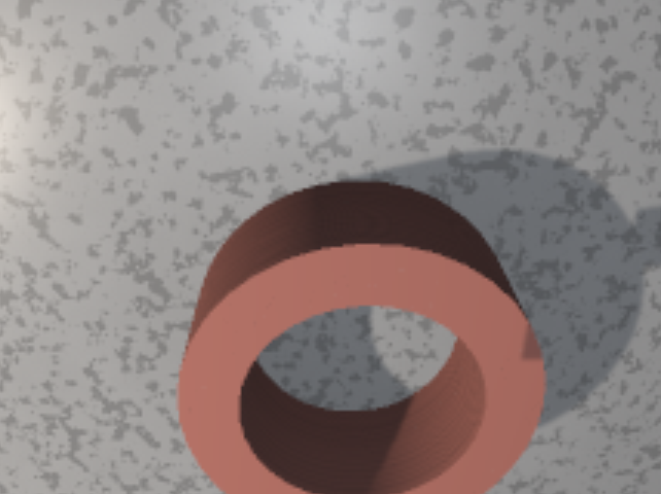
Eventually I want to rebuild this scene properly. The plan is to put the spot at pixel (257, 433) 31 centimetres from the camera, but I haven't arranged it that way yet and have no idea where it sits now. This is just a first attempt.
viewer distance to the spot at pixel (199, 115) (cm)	21.7
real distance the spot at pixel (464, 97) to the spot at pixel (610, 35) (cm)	5.2
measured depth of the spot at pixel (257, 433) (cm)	22.6
